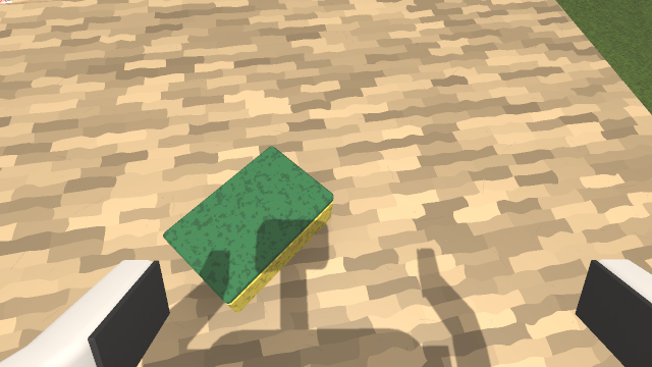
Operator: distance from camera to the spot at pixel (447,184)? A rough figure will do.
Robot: 10 inches
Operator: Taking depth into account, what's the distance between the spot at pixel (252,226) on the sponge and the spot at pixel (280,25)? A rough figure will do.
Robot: 9 inches
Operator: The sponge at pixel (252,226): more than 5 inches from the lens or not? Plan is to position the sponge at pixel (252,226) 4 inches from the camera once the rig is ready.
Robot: yes
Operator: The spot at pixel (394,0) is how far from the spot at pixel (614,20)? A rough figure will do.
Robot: 66 inches
